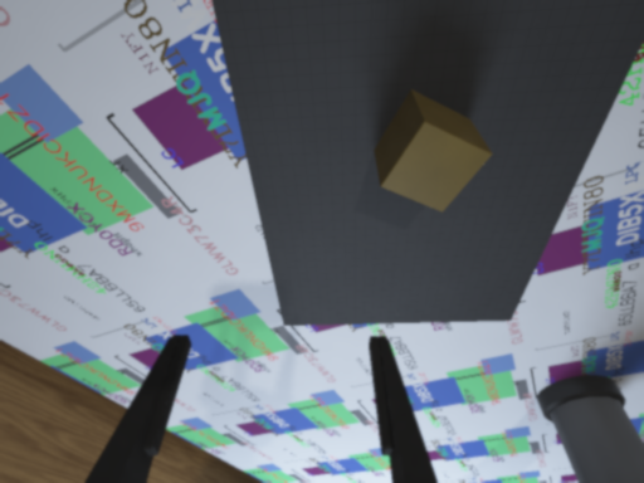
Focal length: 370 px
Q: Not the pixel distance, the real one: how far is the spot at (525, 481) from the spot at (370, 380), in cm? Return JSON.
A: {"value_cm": 50.5}
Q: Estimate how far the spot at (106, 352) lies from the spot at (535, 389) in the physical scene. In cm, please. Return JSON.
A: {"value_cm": 51.3}
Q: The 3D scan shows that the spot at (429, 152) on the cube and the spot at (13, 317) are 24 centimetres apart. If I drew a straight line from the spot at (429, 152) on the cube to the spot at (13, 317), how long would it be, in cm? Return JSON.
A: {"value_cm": 24}
